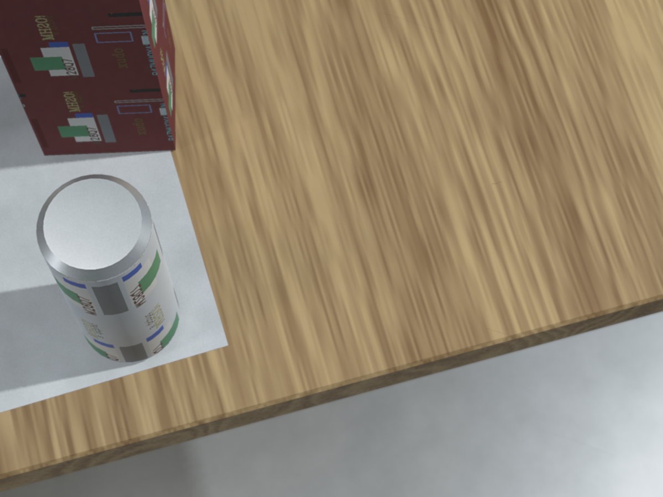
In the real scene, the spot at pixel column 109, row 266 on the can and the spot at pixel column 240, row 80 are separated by 0.22 meters, point to point.
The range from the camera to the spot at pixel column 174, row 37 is 0.87 meters.
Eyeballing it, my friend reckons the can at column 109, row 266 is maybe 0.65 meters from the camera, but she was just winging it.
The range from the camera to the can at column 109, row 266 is 0.67 meters.
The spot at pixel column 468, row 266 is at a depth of 0.81 meters.
